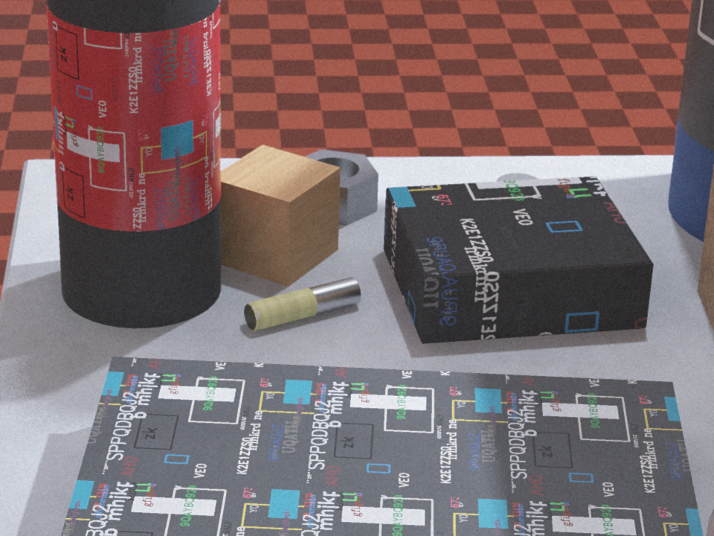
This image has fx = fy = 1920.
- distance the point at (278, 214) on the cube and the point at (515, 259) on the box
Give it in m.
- approximately 0.091 meters
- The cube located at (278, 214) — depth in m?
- approximately 0.718 meters
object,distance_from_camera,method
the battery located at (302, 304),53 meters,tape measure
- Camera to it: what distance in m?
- Roughly 0.703 meters. The 53 meters figure must have the wrong number or unit.
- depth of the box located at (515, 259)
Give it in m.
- approximately 0.695 meters
